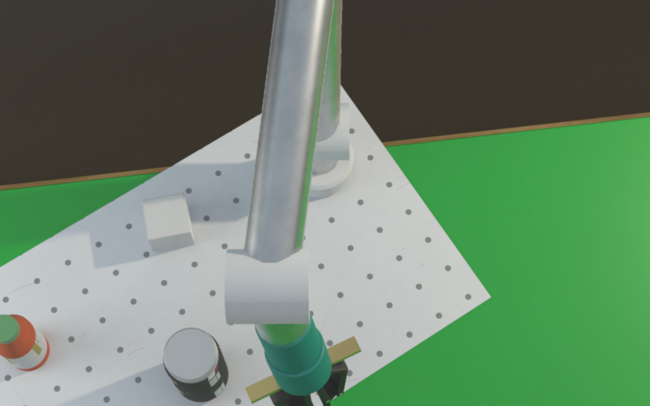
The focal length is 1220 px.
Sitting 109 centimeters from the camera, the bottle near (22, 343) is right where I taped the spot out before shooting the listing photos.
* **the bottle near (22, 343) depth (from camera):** 109 centimeters
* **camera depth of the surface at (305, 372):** 94.5 centimeters
